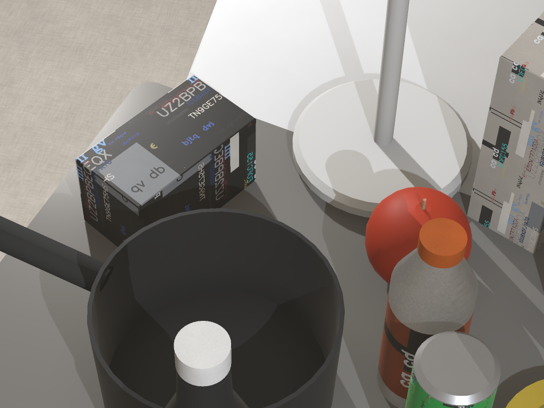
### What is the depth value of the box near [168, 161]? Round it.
98 cm

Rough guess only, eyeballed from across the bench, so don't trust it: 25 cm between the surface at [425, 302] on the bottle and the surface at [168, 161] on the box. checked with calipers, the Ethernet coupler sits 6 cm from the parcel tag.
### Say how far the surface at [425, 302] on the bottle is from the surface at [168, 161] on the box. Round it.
24 cm

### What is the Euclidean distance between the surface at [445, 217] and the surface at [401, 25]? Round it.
15 cm

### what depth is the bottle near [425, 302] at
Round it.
84 cm

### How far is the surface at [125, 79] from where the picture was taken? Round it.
212 cm

